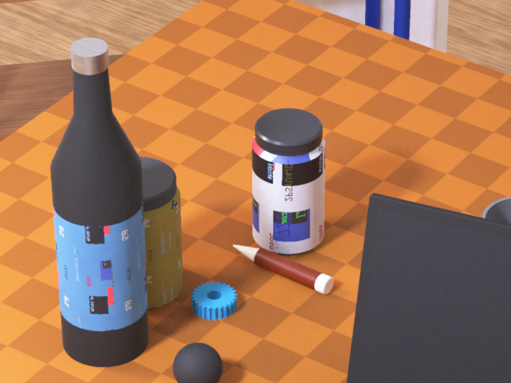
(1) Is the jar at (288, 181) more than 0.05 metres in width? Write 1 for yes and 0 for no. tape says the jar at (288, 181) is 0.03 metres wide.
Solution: 0
